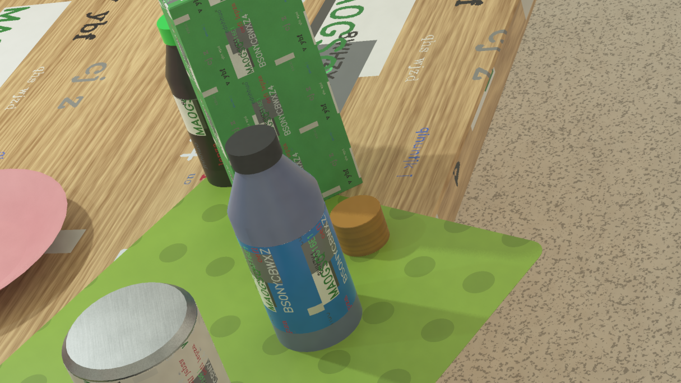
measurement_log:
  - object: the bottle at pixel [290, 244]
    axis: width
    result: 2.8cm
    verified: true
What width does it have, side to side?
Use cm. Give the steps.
True size ≈ 2.8 cm (given)
No estimate is needed, so the answer is 2.8 cm.
